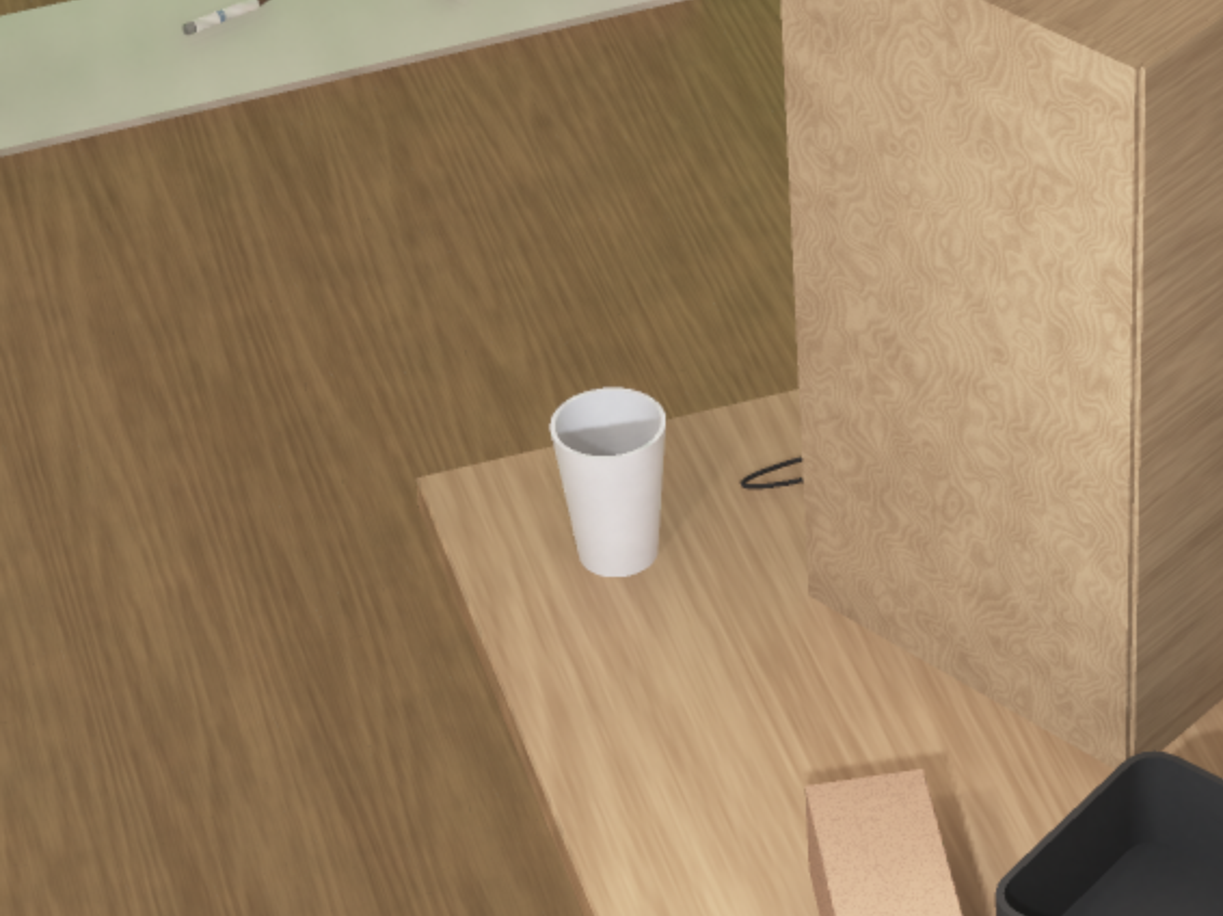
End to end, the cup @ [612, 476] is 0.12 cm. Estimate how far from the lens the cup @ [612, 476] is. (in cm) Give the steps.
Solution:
0.12 cm can't be right, so I'll go by the picture.
Real size ≈ 11.7 cm
Opposite edges: (608, 389), (608, 575)
Apparent size = 575 - 389 = 186 px
Focal length ≈ 4050 px
Distance from the camera = focal length × real size / apparent size = 4050 × 11.7 / 186 = 254.8 cm
